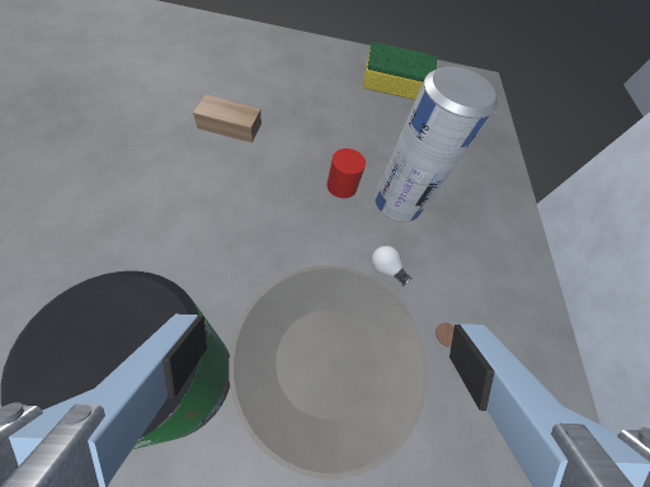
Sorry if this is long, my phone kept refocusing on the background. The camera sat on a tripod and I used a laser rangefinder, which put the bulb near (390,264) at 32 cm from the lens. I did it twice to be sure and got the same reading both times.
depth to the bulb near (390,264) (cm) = 32
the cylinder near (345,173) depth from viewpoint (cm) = 35
